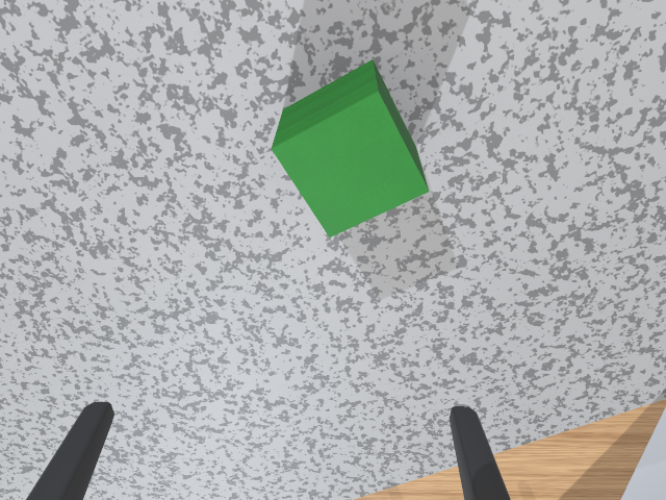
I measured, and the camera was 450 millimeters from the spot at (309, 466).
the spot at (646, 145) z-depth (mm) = 284
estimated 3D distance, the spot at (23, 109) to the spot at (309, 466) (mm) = 344
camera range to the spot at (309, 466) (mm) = 450
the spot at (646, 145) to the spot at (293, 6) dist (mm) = 201
